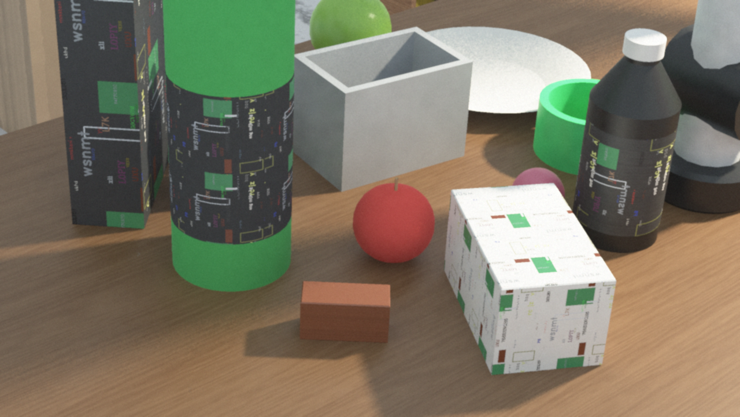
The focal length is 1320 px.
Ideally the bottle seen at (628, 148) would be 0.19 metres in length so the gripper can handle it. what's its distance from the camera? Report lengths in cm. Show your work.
Real size ≈ 17.2 cm
Edges: (608, 251), (648, 29)
Size in pixels = √((648 − 608)² + (251 − 29)²) = 226 px
Distance = focal length × real size ÷ size in pixels = 1320 × 17.2 ÷ 226 = 100.5 cm
